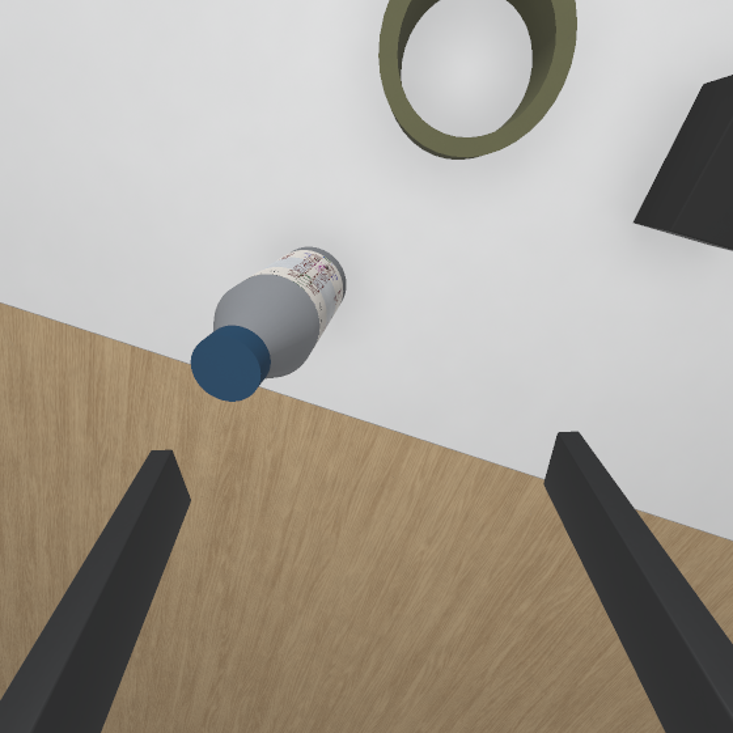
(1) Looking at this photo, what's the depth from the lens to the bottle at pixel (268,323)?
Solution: 7.6 inches.
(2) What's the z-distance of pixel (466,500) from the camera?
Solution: 45.5 inches.
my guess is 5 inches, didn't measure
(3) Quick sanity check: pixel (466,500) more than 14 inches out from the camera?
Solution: Yes.
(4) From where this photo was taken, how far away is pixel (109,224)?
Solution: 12.5 inches.
